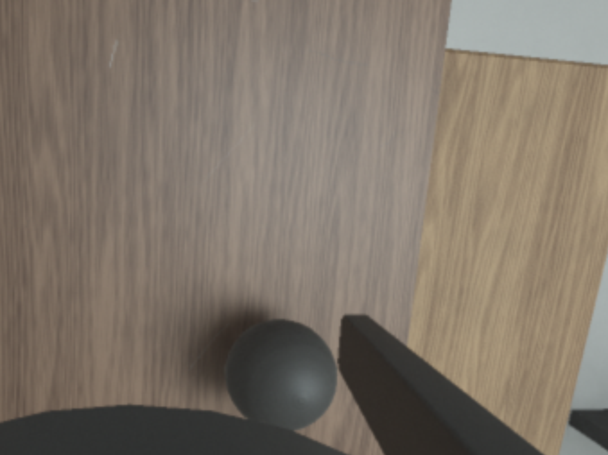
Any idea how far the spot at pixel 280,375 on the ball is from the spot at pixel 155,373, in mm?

73

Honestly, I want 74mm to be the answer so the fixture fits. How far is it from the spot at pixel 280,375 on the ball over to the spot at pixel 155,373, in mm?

73

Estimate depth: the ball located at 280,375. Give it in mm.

349

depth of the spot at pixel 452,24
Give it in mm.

1389

